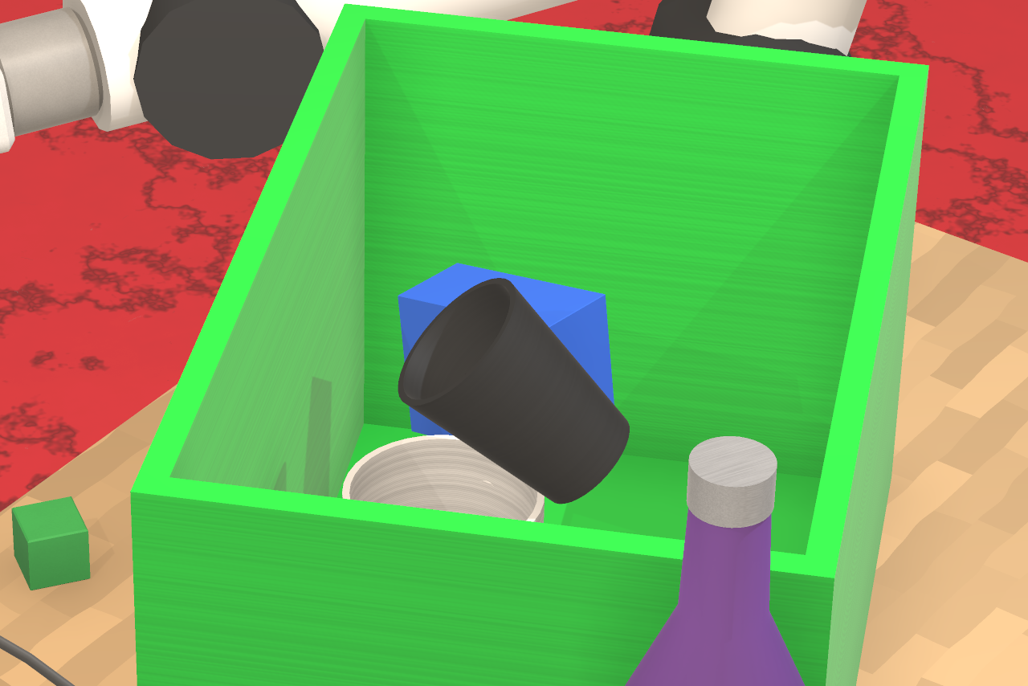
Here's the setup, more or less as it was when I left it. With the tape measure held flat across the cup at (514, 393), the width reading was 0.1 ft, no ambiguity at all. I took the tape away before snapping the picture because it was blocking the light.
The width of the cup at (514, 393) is 0.1 ft.
